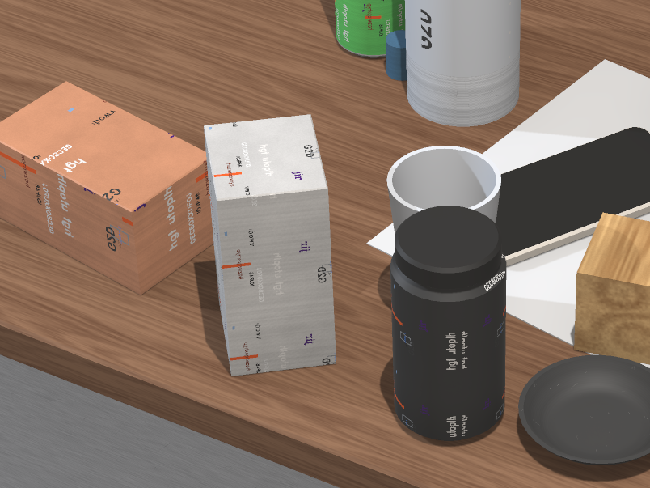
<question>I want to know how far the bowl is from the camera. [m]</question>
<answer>about 1.44 m</answer>
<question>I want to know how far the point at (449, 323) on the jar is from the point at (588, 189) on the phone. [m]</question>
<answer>about 0.26 m</answer>
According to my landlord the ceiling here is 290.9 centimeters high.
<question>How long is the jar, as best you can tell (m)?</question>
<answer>about 0.14 m</answer>
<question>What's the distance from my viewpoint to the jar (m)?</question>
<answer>about 1.36 m</answer>
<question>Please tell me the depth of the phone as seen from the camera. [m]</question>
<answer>about 1.59 m</answer>
